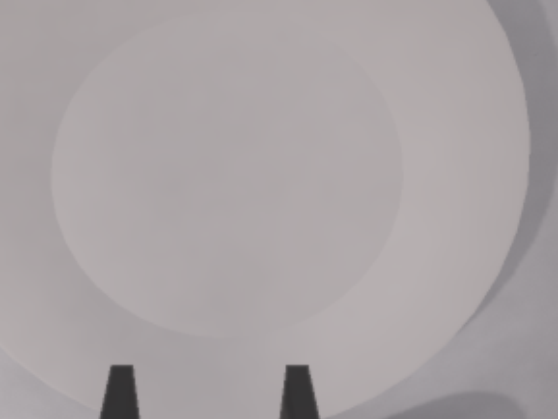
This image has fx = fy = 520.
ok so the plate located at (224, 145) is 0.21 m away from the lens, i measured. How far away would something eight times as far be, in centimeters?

168cm

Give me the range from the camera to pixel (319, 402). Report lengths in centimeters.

Roughly 25.8cm

